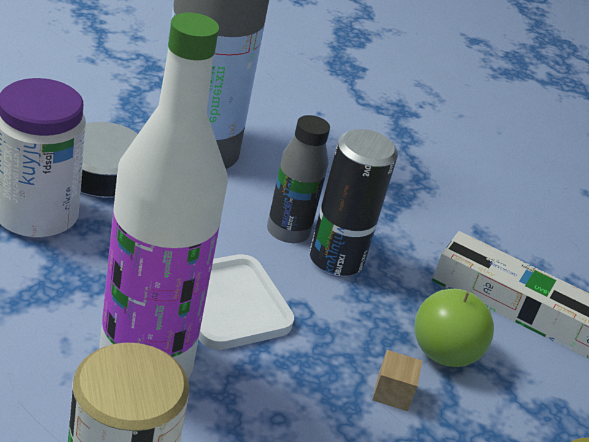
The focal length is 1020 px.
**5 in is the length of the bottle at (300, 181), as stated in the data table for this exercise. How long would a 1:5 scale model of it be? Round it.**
1 in

